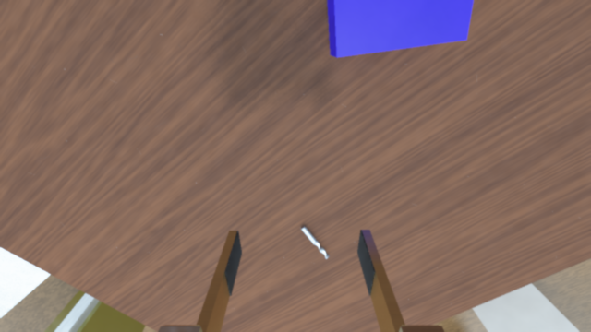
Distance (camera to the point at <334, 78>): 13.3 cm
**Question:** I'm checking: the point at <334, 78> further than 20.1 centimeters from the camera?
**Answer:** no

